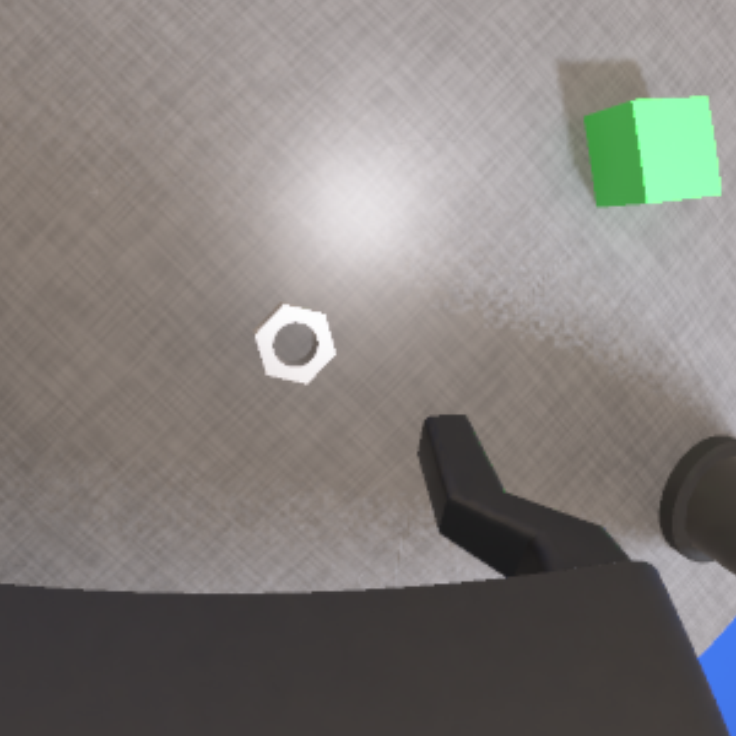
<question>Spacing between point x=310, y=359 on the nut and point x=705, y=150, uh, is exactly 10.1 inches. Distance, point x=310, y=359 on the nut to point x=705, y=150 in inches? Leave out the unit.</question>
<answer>10.1</answer>
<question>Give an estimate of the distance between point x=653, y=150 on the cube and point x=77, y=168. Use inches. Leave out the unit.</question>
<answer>12.6</answer>
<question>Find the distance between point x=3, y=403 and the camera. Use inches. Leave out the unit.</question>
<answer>14.3</answer>
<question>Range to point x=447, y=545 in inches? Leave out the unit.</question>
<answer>17.1</answer>
